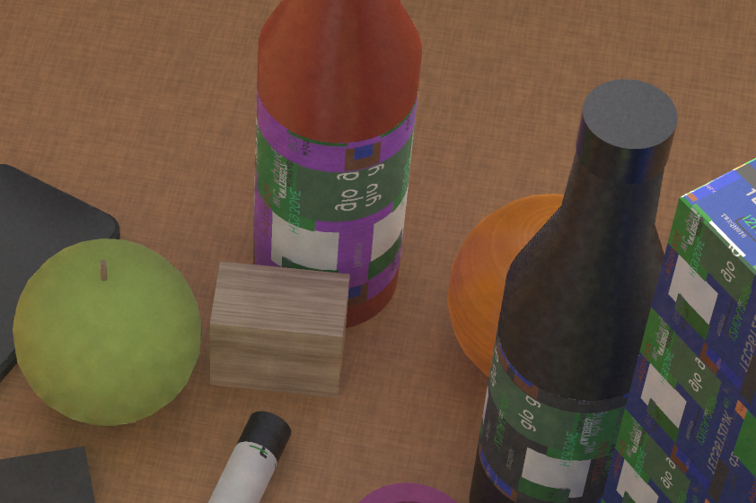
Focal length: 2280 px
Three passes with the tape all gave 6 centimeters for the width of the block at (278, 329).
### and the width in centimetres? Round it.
6 centimeters

